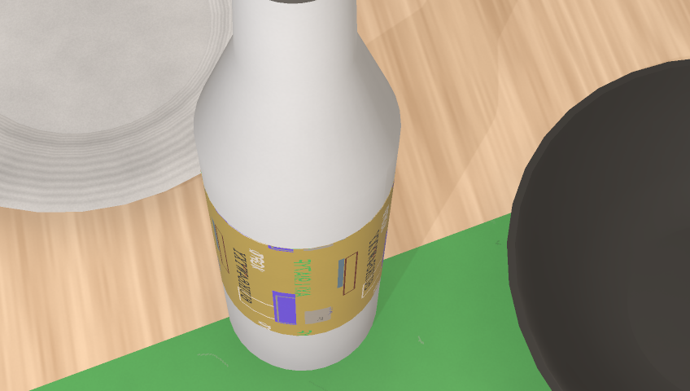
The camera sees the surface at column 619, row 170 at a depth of 45.4 centimeters.
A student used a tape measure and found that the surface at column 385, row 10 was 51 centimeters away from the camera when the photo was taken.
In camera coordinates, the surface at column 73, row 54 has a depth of 49 centimeters.
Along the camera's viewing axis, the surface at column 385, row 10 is 51 centimeters out.
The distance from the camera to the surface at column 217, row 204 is 32.7 centimeters.
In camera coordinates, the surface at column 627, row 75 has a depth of 44.1 centimeters.
